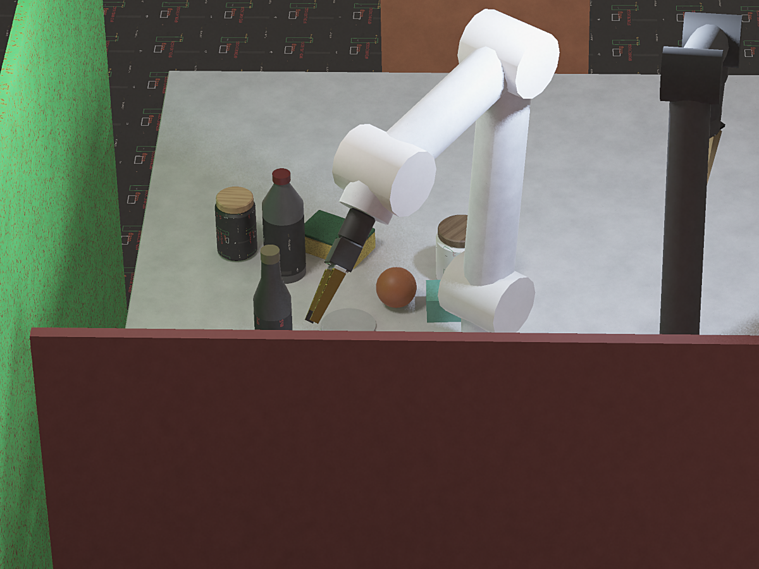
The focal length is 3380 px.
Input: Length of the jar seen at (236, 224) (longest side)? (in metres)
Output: 0.12 metres.
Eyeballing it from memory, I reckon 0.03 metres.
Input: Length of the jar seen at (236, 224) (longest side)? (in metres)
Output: 0.12 metres.
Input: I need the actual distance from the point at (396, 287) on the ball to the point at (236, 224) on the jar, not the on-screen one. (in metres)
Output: 0.3 metres.
